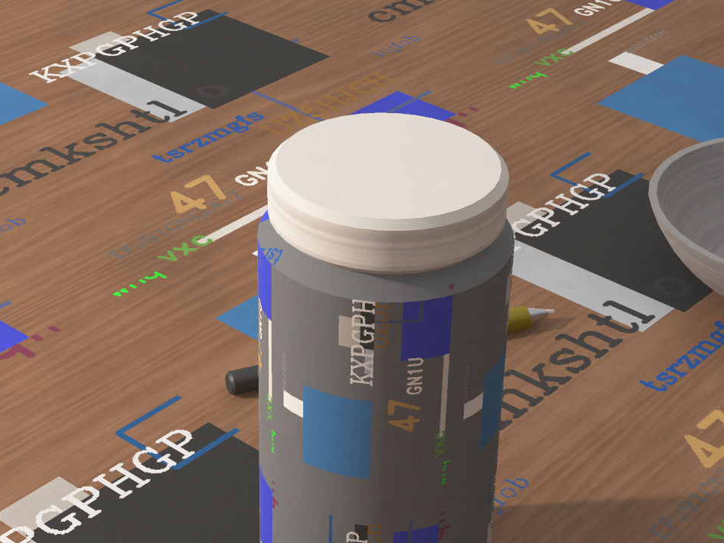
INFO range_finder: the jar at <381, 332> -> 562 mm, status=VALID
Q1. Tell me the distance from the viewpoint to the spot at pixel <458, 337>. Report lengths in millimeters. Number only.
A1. 571

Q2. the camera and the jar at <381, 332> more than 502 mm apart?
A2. yes

